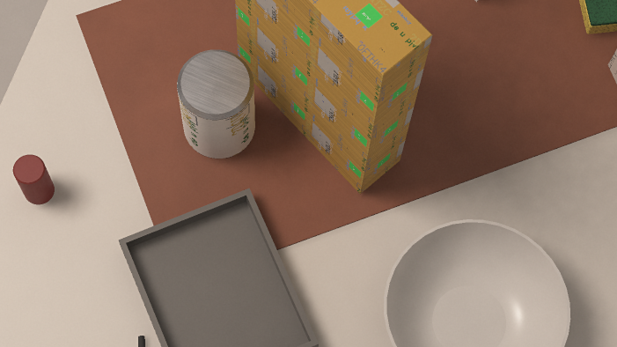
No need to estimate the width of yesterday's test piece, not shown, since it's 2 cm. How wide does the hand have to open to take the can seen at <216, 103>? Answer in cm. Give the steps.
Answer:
Depth ≈ 124.9 cm
Edge pixels: (180, 104), (254, 102)
Apparent size = √((254 − 180)² + (104 − 102)²) = 74 px
Focal length ≈ 1300 px
Physical size = depth × apparent size ÷ focal length = 124.9 × 74 ÷ 1300 = 7.1 cm
